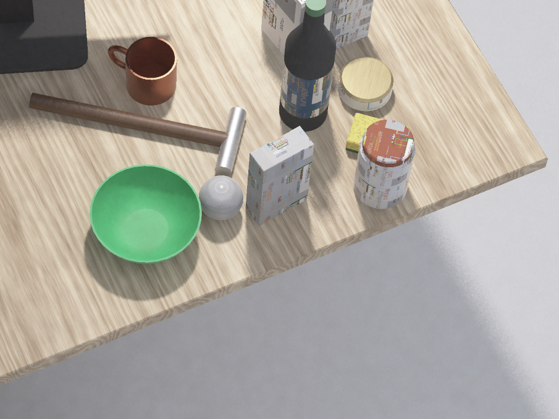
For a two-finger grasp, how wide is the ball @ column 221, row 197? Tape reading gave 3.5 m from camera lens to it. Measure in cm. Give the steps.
Depth ~ 350.0 cm (your figure)
Endpoints: (199, 197), (243, 197)
Span in pixels = 243 - 199 = 44 px
Focal length ~ 2110 px
Real span = depth * span in pixels / focal length = 350.0 * 44 / 2110 = 7.3 cm
